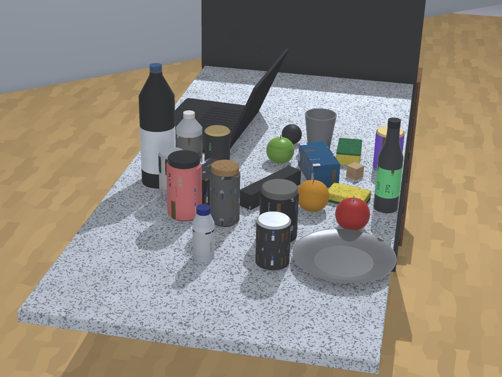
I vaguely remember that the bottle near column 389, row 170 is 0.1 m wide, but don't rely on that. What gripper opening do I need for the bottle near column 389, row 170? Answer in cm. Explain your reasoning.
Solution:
Depth ≈ 209.6 cm
Edges: (377, 164), (402, 166)
Span in the image = √((402 − 377)² + (166 − 164)²) = 25 px
Focal length ≈ 890 px
True span = depth × span in the image / focal length = 209.6 × 25 / 890 = 5.9 cm
